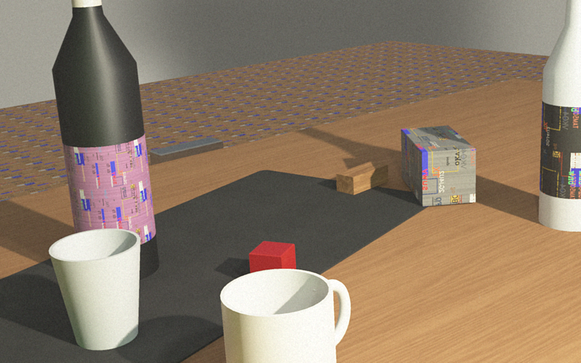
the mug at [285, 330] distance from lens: 24.3 inches
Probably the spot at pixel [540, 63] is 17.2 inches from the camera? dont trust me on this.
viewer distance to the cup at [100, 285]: 29 inches
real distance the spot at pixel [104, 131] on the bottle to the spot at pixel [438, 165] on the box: 17.5 inches
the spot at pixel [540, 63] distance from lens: 221.4 inches
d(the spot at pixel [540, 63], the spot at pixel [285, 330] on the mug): 211.1 inches
